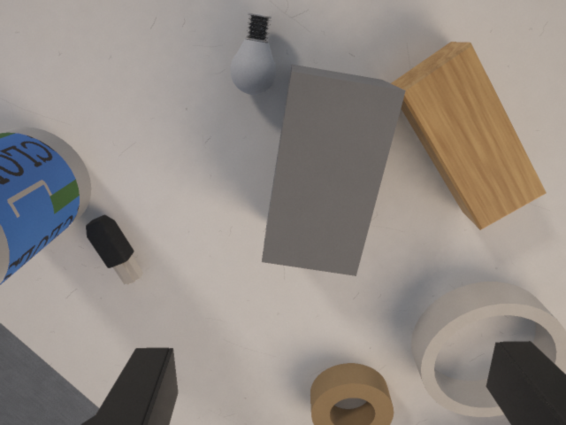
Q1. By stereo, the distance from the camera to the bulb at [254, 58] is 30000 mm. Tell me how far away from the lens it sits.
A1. I think there's been a mix-up: it looks like 198 mm, not 30000 mm.

